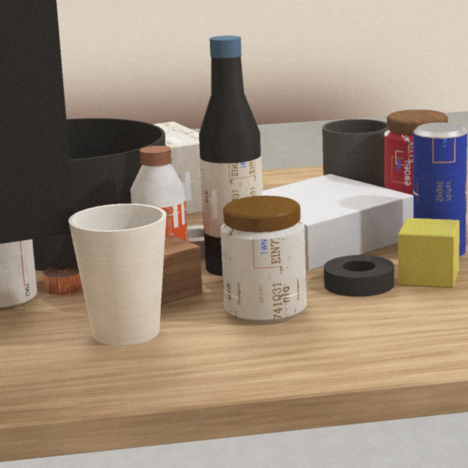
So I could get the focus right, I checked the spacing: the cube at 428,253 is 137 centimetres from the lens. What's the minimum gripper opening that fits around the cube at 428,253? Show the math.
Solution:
Depth ≈ 137.0 cm, as given
Edge pixels: (398, 253), (459, 253)
Apparent size = 459 − 398 = 61 px
Focal length ≈ 1270 px
Actual size = depth × apparent size ÷ focal length = 137.0 × 61 ÷ 1270 = 6.6 cm
